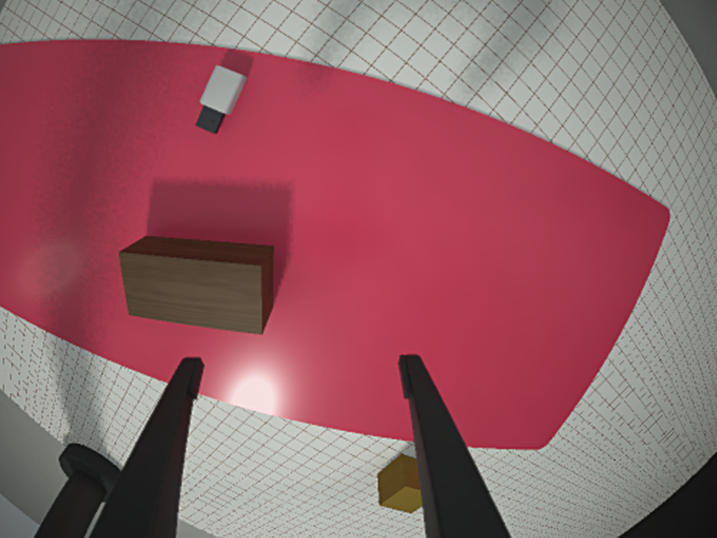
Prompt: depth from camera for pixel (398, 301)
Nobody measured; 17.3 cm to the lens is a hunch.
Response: 20.5 cm

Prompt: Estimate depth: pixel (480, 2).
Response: 14.4 cm

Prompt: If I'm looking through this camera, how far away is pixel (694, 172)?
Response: 17.9 cm

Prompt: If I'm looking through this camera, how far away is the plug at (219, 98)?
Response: 15.1 cm

